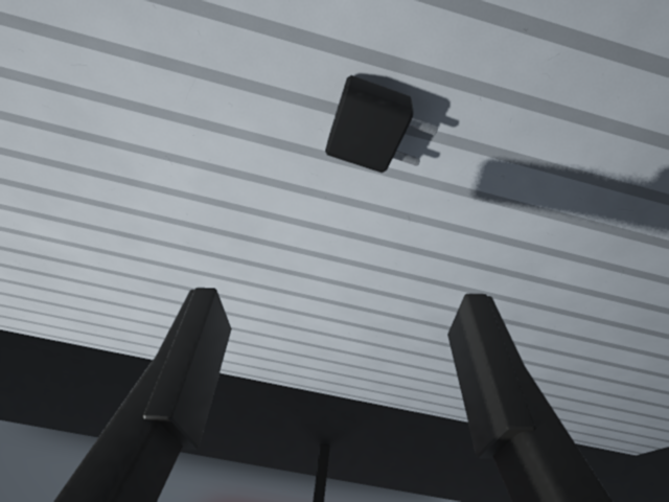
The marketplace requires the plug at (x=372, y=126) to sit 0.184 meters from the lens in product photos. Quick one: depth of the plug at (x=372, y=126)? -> Depth: 0.159 meters.
